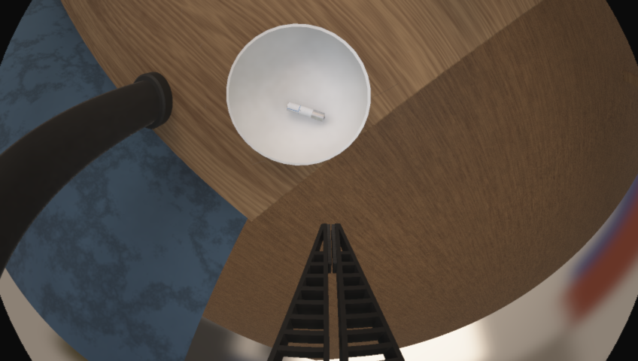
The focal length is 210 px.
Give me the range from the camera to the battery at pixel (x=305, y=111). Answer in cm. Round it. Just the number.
23

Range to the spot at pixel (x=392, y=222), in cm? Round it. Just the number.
128

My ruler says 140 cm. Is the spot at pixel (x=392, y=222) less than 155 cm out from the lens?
Yes

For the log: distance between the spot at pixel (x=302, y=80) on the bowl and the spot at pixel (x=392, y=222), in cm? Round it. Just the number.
134

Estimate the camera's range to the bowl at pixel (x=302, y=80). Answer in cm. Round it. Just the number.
24

